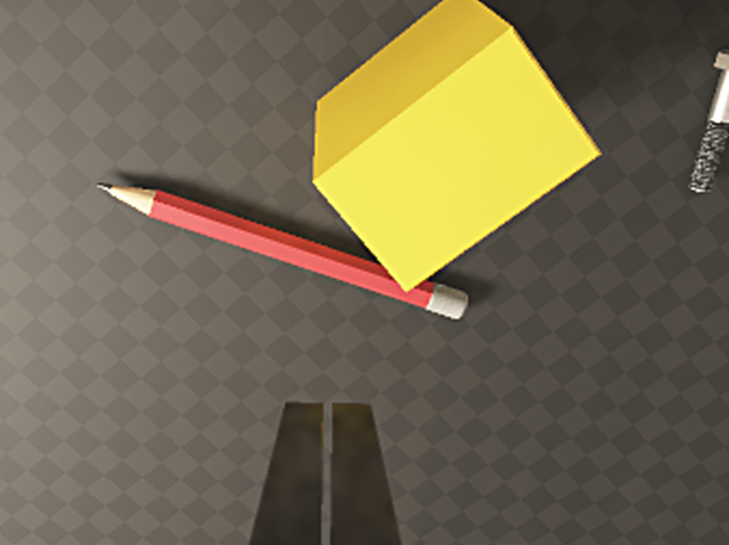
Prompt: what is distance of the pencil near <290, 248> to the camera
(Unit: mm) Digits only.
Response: 324

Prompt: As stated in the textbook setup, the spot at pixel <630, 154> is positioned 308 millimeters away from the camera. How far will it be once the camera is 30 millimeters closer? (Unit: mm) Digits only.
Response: 278

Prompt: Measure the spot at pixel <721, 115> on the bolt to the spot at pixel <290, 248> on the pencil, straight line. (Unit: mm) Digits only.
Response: 149

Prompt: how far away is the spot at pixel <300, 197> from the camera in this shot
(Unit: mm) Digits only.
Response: 309

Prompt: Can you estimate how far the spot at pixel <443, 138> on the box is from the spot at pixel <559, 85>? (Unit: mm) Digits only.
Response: 102

